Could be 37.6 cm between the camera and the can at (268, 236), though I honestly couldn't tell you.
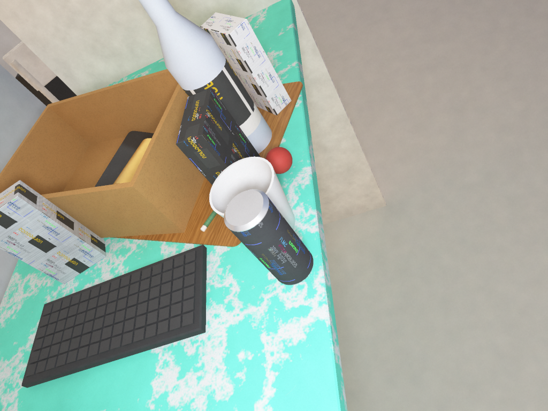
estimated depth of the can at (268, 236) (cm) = 45.1
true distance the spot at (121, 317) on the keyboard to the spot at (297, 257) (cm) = 27.9
